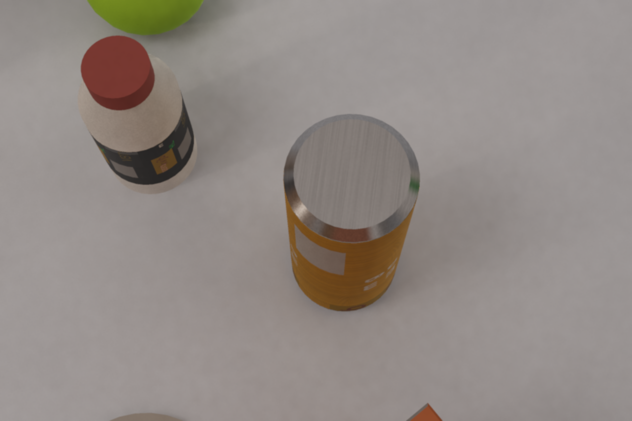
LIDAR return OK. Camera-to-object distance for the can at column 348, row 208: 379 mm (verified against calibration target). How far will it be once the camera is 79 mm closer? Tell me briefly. It works out to 300 mm.
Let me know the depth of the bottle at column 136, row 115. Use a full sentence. The camera depth at the bottle at column 136, row 115 is 445 mm.
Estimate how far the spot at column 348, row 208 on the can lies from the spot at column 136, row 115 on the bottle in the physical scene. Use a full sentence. The straight-line distance between the spot at column 136, row 115 on the bottle and the spot at column 348, row 208 on the can is 121 mm.
